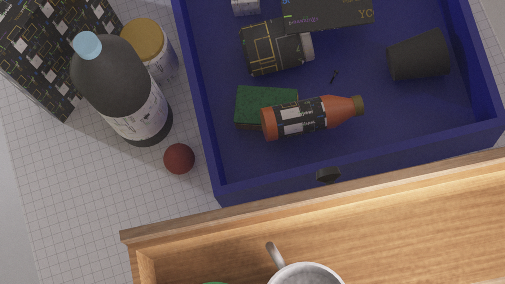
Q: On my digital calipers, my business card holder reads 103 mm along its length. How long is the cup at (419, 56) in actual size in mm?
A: Estimated 88 mm.
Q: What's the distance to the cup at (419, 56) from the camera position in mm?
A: Maybe 1172 mm.
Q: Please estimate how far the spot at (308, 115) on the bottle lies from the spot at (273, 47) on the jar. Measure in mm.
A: Approximately 118 mm.
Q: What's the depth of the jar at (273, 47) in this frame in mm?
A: Maybe 1189 mm.
